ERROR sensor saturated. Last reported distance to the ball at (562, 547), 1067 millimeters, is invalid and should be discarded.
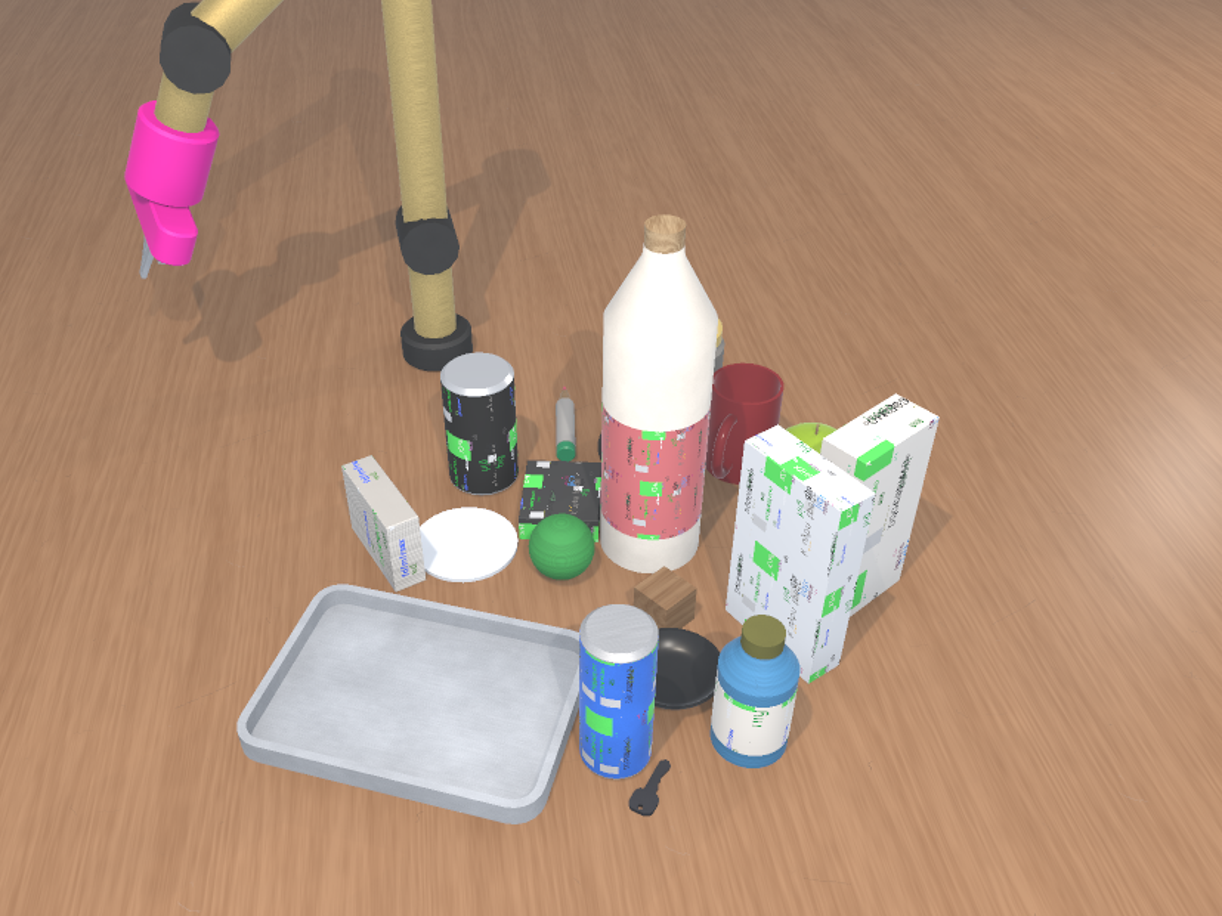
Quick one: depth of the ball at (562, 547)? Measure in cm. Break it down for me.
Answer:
Real size: about 5.3 cm
Opposite edges: (529, 547), (593, 547)
Size in the image = 593 - 529 = 64 px
Focal length: about 1150 px
Distance = focal length * real size / size in the image = 1150 * 5.3 / 64 = 95.2 cm
